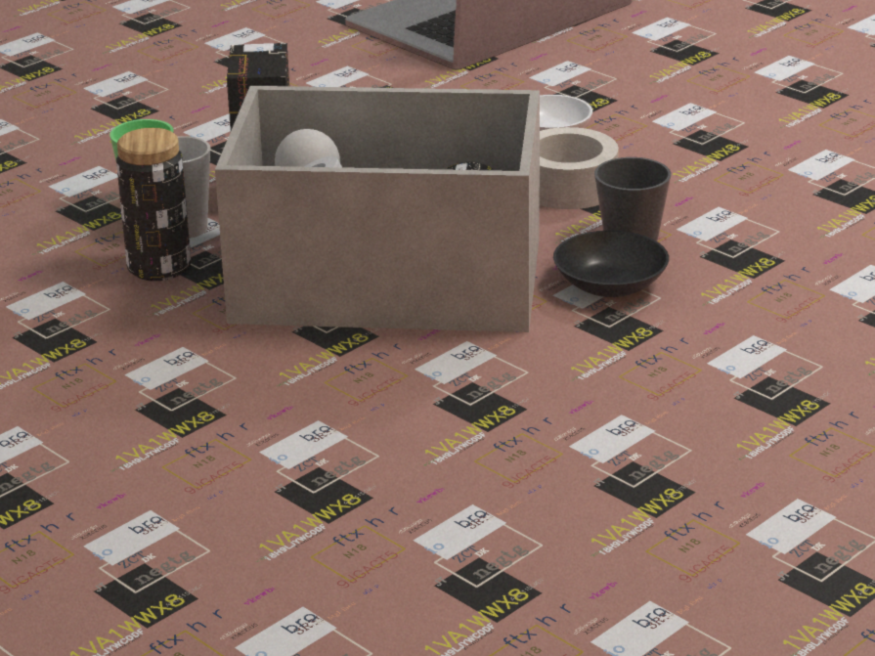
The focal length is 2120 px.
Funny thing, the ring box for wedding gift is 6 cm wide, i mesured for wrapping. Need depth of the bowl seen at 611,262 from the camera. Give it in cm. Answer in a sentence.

The bowl seen at 611,262 sits 218 cm from the camera.

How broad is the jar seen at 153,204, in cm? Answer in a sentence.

Edge to edge, the jar seen at 153,204 spans 7 cm.

